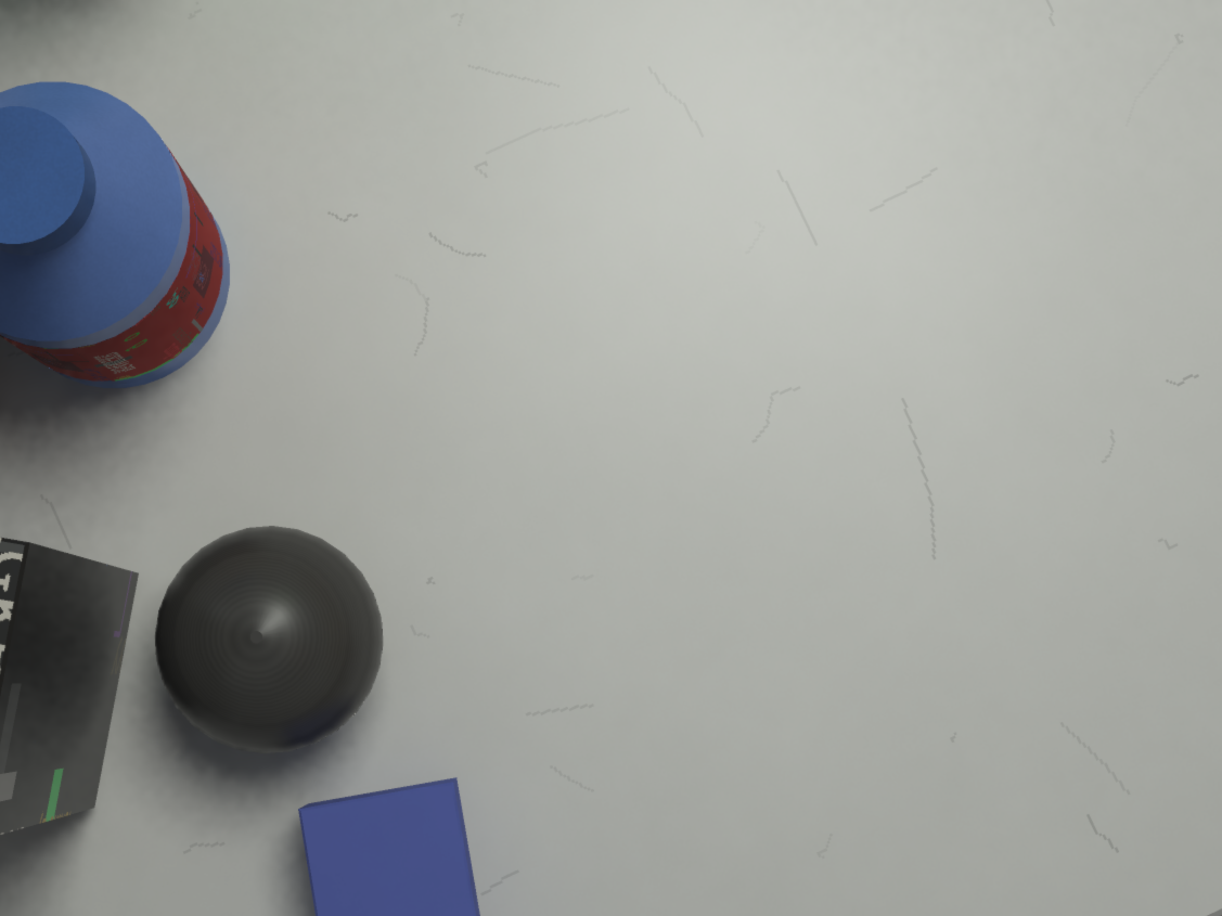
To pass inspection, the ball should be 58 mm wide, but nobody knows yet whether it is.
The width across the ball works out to 55 mm.
